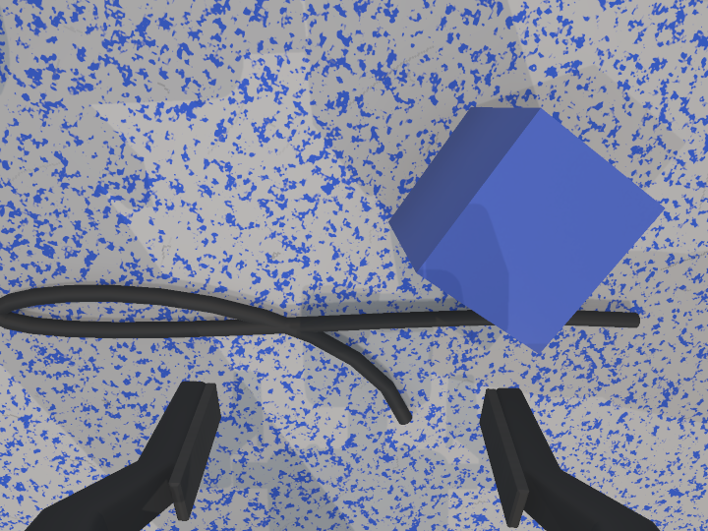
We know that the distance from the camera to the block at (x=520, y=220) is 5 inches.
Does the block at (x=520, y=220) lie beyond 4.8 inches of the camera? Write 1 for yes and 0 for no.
1
